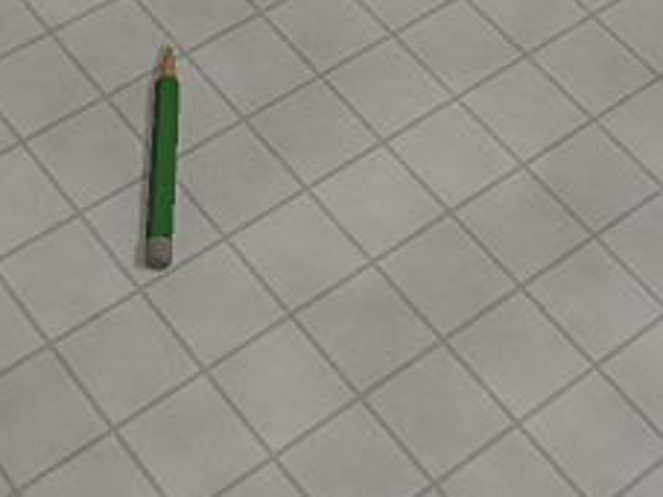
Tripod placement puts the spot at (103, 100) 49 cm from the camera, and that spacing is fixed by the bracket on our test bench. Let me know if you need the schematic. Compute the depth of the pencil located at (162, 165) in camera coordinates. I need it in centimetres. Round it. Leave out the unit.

47

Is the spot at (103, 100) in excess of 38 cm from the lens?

yes

